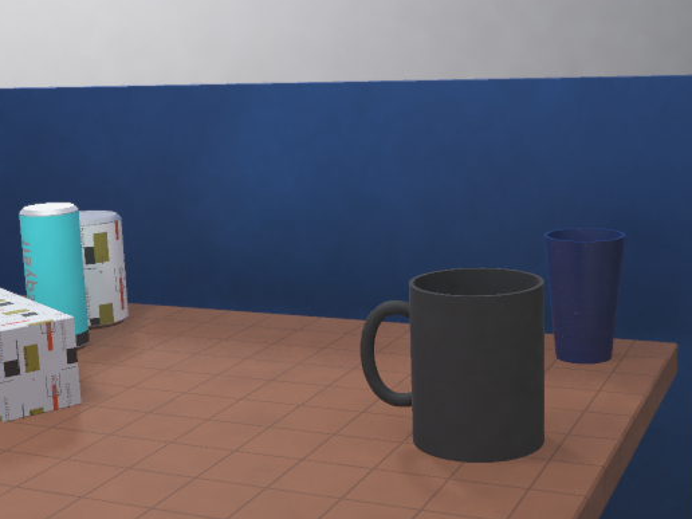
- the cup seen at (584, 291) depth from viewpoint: 0.954m
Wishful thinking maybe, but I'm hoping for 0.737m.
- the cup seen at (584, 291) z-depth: 0.954m
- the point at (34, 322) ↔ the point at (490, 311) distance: 0.362m
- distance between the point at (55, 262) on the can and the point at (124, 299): 0.135m
